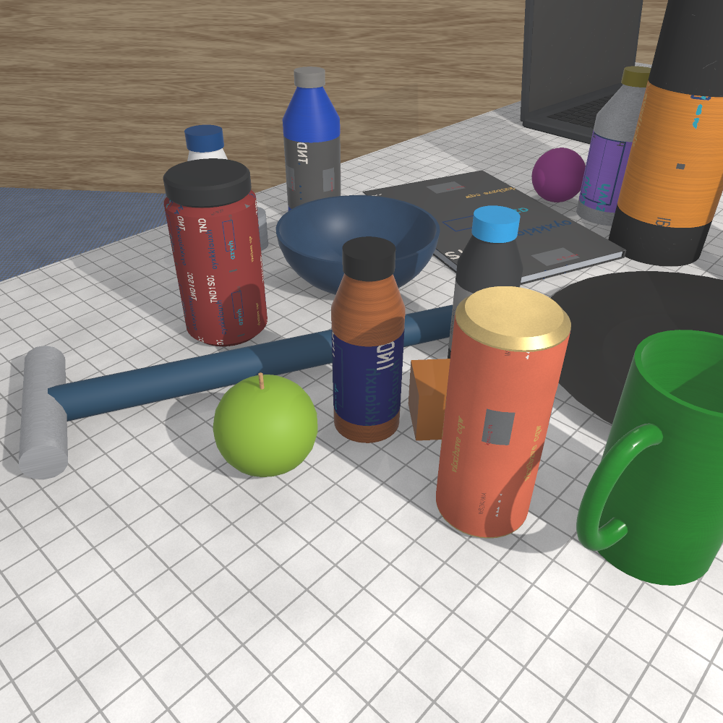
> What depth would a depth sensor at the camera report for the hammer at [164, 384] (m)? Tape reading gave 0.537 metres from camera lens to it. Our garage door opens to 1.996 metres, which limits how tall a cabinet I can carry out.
0.537 metres
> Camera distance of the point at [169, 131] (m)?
3.71 metres
